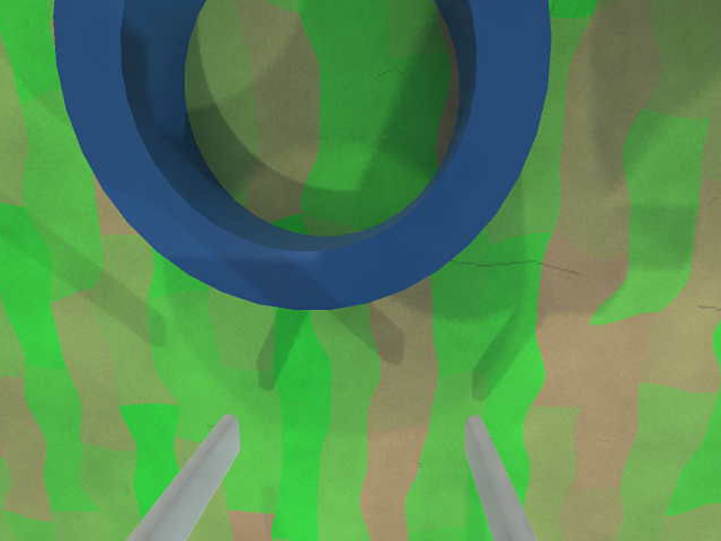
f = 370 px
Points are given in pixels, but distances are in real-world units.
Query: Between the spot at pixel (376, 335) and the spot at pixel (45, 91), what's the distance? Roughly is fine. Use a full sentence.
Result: The segment joining the spot at pixel (376, 335) and the spot at pixel (45, 91) has a length of 5 in.
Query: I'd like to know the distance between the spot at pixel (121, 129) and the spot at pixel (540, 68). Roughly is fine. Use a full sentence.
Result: Going straight from the spot at pixel (121, 129) to the spot at pixel (540, 68) covers 4 in.
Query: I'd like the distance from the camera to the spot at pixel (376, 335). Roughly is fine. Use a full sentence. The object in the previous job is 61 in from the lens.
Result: Measured from the camera, the spot at pixel (376, 335) is 5 in away.
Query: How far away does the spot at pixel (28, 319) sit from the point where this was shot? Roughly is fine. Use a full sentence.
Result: Along the camera's viewing axis, the spot at pixel (28, 319) is 5 in out.
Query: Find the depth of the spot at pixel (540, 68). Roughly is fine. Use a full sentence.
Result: The camera depth at the spot at pixel (540, 68) is 3 in.
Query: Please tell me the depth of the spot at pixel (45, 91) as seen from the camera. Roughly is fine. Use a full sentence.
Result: Measured from the camera, the spot at pixel (45, 91) is 4 in away.
